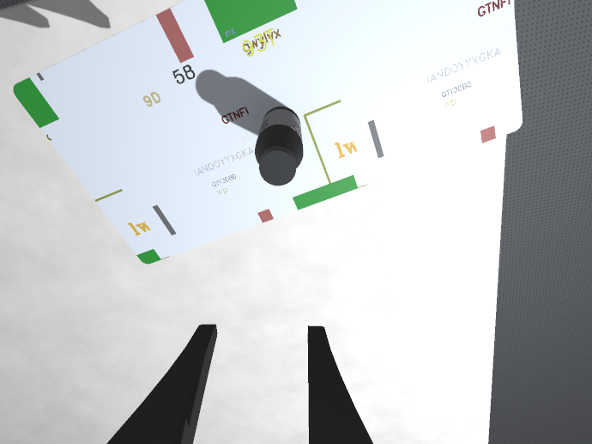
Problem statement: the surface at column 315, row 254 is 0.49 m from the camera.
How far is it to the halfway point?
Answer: That would be 0.245 m.
